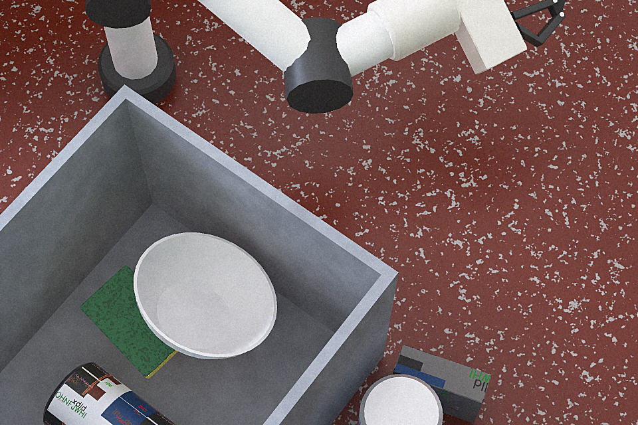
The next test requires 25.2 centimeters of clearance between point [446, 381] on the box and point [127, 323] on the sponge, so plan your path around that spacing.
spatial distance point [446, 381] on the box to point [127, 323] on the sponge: 30 centimeters.
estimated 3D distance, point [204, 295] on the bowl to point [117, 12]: 28.5 centimeters.
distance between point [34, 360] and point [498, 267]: 47.6 centimeters.
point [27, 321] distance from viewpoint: 121.2 centimeters.
